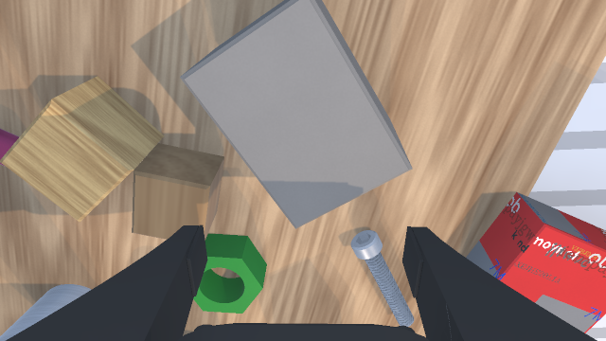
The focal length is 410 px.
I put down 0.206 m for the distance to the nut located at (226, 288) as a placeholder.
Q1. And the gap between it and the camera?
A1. ~0.238 m

